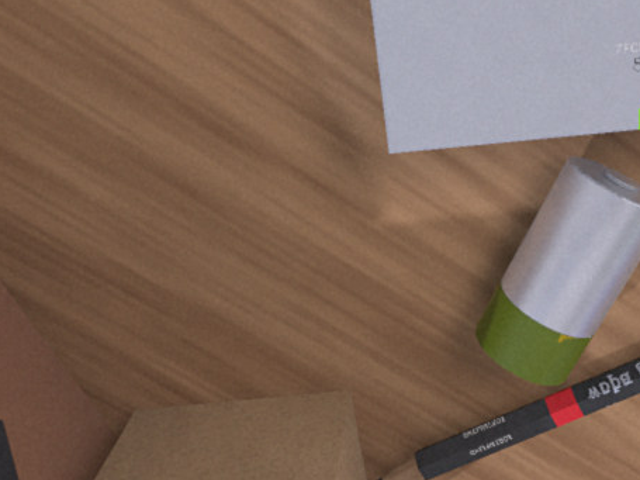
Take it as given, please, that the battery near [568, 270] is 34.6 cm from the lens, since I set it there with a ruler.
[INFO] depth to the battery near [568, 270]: 34.6 cm
